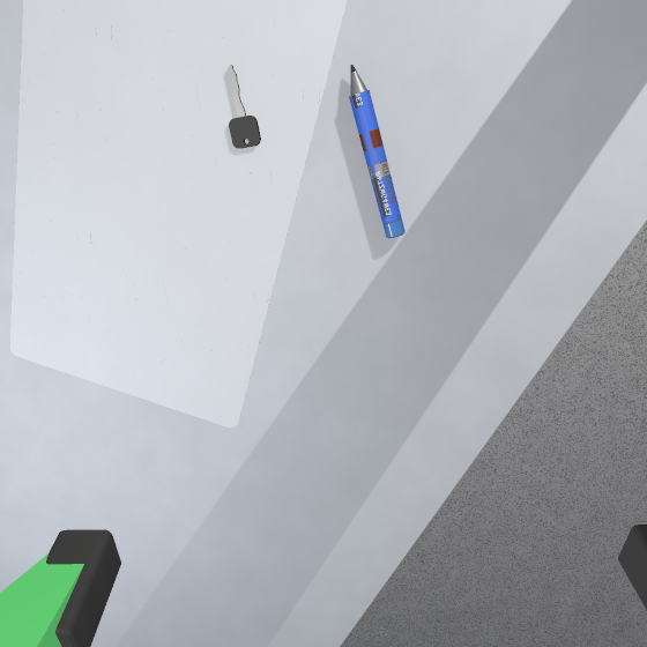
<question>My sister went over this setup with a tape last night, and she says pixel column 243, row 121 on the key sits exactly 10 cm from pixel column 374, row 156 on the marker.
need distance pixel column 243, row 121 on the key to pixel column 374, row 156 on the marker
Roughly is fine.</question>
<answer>I get 10 cm.</answer>
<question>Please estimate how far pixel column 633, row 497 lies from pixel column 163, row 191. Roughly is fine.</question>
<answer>Straight line: 156 cm.</answer>
